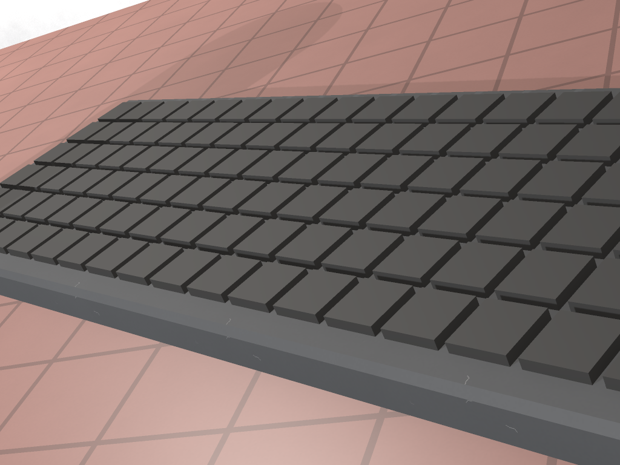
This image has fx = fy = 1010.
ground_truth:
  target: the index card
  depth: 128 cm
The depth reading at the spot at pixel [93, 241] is 34.2 cm.
